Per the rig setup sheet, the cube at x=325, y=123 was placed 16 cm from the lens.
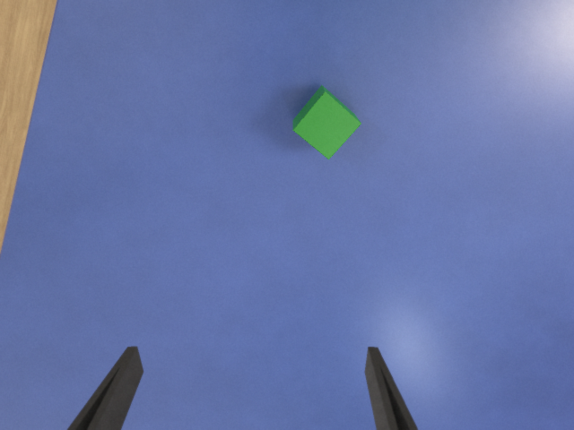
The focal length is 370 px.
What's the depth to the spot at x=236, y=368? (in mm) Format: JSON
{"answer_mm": 257}
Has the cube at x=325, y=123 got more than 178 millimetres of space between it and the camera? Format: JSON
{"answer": false}
